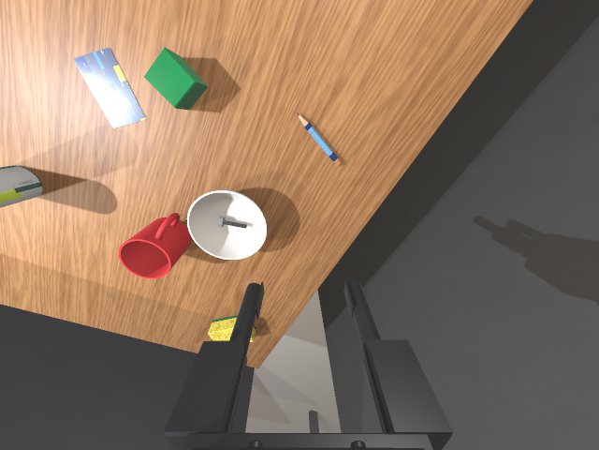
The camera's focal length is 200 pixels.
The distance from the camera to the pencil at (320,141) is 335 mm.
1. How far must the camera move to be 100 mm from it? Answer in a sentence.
Going by the figure you gave, it's 235 mm.
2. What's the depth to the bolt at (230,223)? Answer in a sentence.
That's 386 mm.
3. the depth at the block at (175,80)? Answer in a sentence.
The depth is 261 mm.
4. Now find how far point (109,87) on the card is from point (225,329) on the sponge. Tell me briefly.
502 mm
